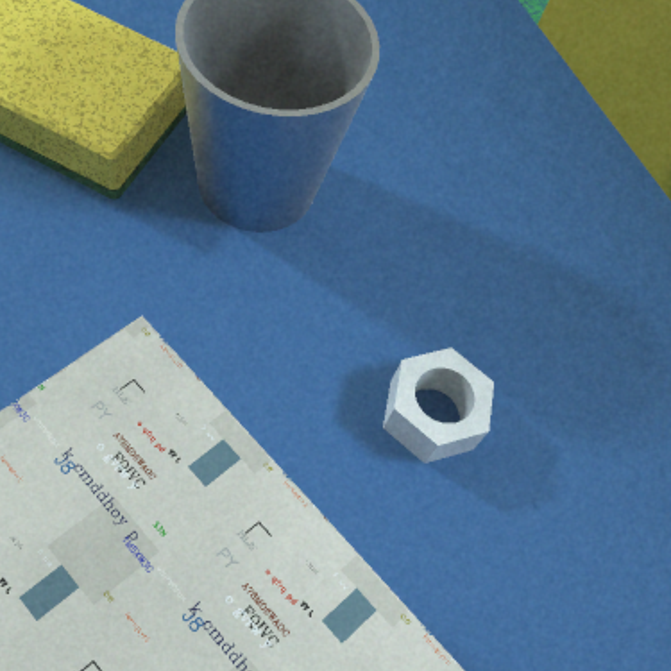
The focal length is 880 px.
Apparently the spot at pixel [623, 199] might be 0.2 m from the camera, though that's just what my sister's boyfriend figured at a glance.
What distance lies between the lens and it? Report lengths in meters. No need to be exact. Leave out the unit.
0.45
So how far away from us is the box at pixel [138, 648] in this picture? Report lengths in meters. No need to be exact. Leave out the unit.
0.22
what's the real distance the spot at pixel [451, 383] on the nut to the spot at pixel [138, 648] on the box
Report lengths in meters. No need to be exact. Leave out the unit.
0.19
